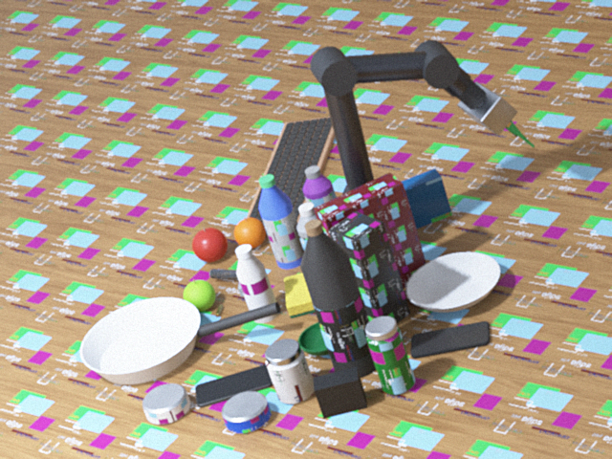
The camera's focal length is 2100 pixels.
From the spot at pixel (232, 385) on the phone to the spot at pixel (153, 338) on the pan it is 0.3 m.
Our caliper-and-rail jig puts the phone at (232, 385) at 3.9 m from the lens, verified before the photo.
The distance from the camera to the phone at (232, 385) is 3.9 m.
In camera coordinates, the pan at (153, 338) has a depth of 4.1 m.
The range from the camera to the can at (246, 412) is 3.8 m.
